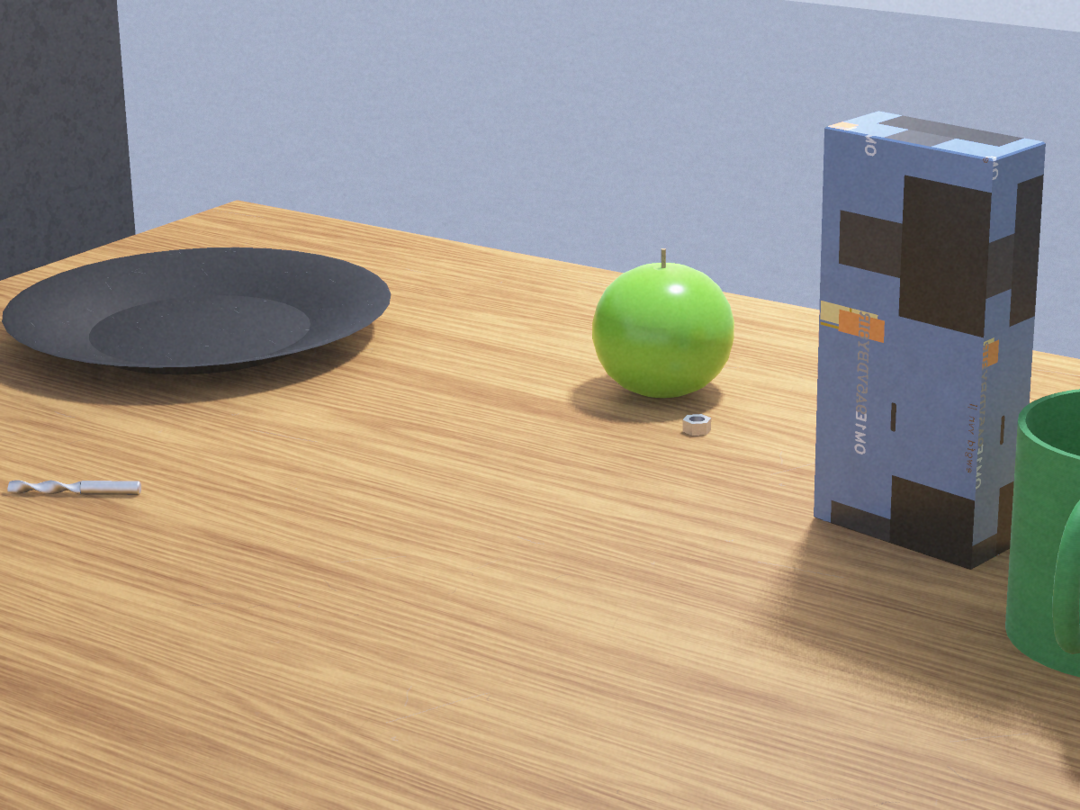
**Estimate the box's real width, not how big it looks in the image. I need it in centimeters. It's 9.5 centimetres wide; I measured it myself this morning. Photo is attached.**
9.5

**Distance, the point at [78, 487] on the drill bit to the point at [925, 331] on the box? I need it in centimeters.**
41

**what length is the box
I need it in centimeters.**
19

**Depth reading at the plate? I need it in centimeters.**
136.6

